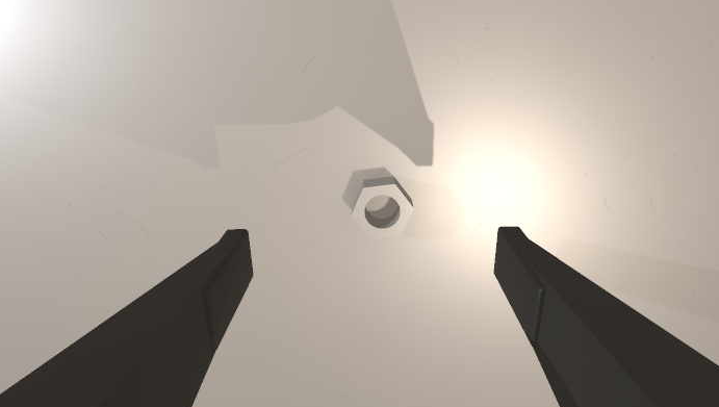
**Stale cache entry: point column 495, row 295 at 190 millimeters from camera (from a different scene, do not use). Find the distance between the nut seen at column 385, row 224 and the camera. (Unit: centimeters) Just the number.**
21.9

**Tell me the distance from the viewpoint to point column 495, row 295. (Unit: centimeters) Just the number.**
23.9

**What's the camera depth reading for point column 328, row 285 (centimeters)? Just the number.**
24

